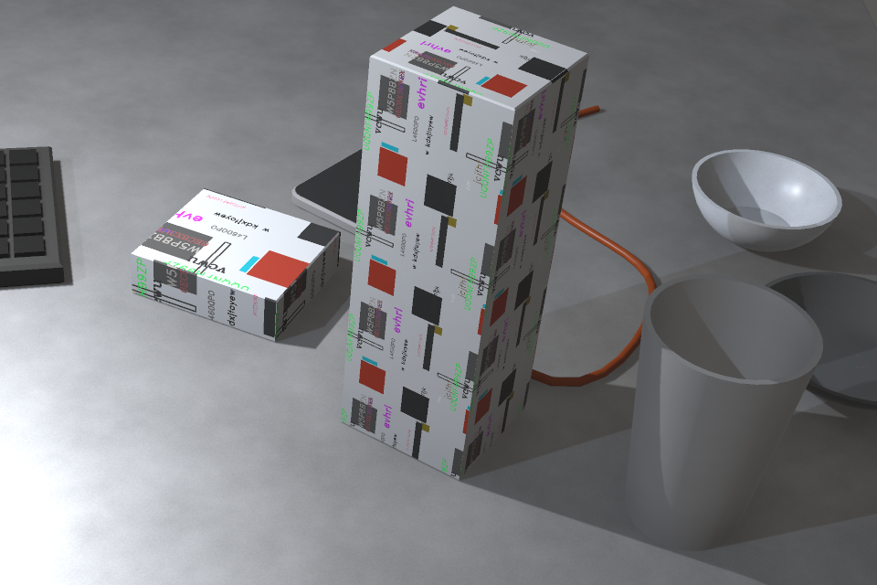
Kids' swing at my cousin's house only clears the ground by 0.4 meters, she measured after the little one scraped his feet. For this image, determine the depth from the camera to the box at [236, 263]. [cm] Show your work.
Physical span ≈ 9.7 cm
Opposite edges: (152, 235), (319, 290)
Apparent span = √((319 − 152)² + (290 − 235)²) = 176 px
Focal length ≈ 1390 px
Distance from the camera = focal length × physical span ÷ apparent span = 1390 × 9.7 ÷ 176 = 76.6 cm
